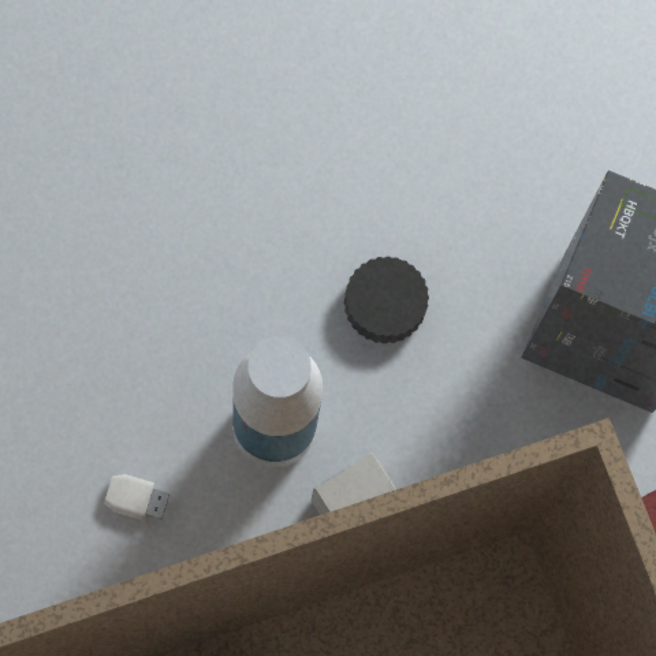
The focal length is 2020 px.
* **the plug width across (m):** 0.019
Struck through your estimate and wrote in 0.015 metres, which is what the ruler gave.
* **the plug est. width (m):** 0.015
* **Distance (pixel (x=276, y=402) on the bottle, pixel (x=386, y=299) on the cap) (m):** 0.113
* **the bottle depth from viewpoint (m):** 0.746
